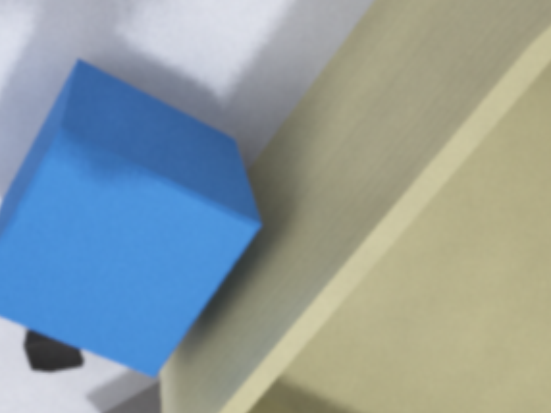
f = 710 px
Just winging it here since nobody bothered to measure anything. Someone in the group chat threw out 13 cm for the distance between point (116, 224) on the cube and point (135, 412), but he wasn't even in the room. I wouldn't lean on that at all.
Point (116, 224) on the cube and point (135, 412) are 11.1 cm apart.
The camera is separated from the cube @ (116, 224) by 16.2 cm.
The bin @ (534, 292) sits 26.1 cm from the camera.
